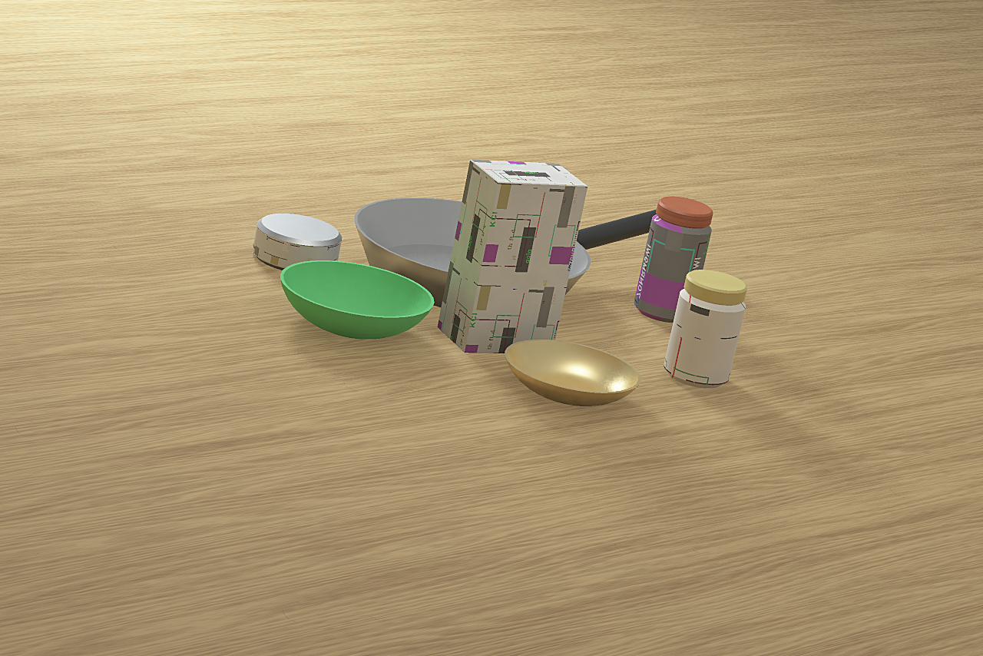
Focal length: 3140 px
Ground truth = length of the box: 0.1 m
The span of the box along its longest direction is 0.1 m.
